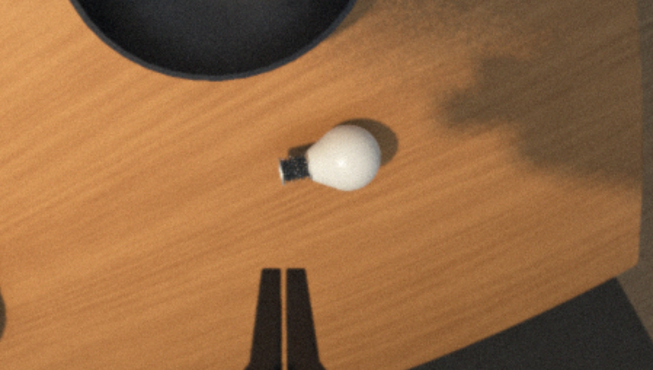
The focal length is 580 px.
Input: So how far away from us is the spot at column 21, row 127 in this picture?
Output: roughly 29 centimeters
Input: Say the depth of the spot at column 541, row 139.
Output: roughly 37 centimeters
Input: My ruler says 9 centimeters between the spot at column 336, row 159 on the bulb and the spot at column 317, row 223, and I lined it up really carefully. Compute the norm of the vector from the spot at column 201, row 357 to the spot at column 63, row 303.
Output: roughly 14 centimeters
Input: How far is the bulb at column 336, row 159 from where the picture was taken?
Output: roughly 32 centimeters
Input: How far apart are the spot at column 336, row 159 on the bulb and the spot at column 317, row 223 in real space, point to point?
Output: 9 centimeters
